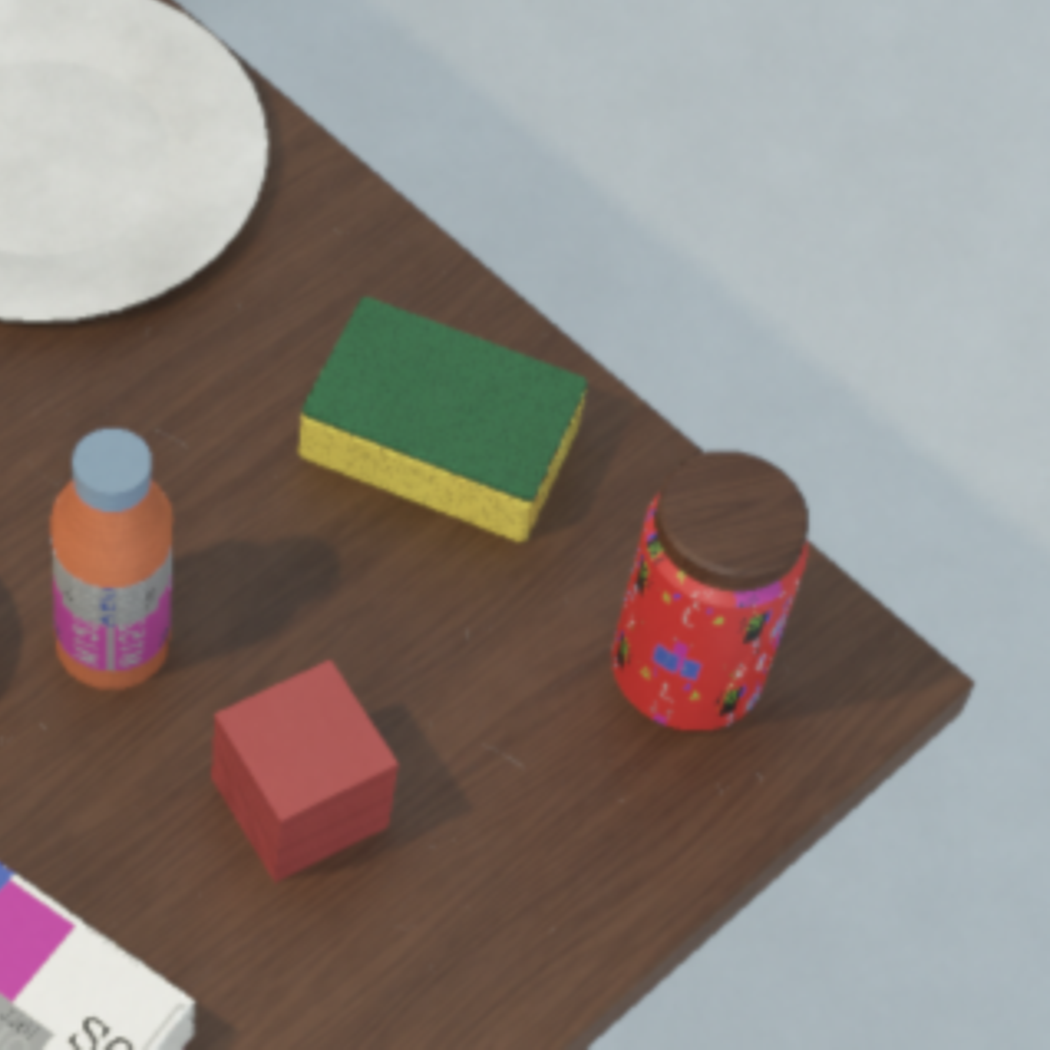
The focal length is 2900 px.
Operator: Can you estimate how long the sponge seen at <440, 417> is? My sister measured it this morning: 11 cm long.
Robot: 11 cm
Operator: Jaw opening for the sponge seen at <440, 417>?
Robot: Approx. 8 cm
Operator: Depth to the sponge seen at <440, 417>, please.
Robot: Approx. 123 cm
